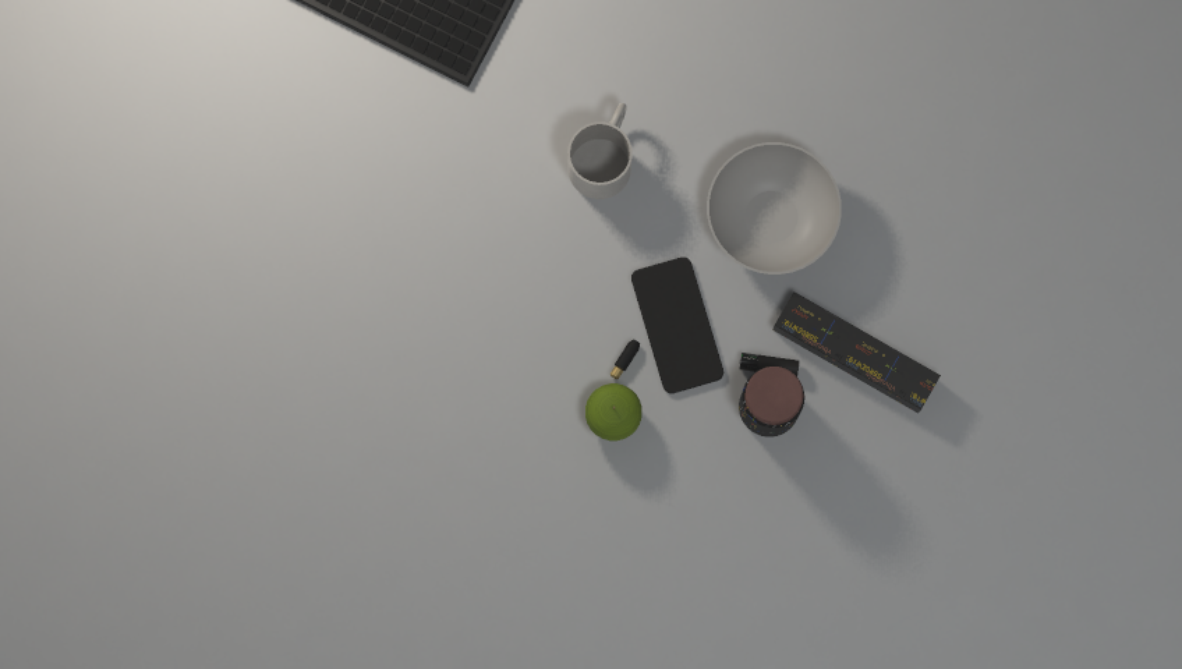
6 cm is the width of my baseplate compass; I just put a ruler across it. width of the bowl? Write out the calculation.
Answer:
Depth: about 378.4 cm
Edge pixels: (707, 208), (841, 208)
Size in pixels = 841 - 707 = 134 px
Focal length: about 3150 px
Actual size = depth * size in pixels / focal length = 378.4 * 134 / 3150 = 16.1 cm
